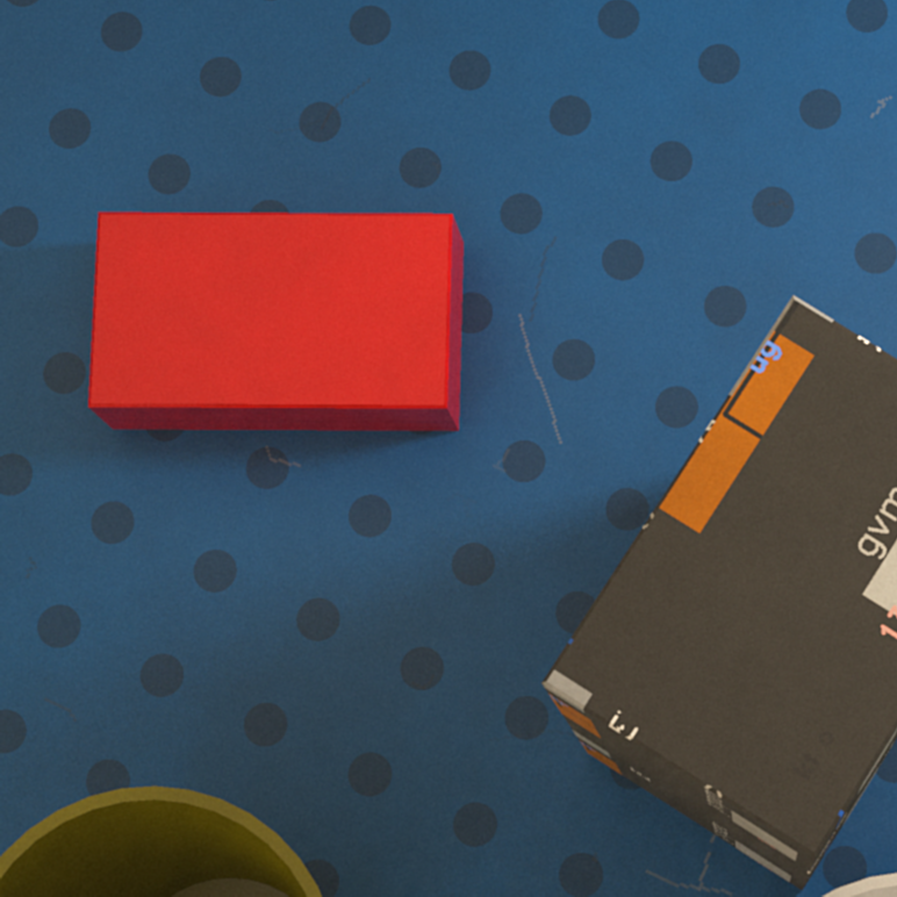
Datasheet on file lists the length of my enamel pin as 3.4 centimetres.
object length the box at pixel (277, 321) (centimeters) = 9.4
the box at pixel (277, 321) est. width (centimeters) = 5.6
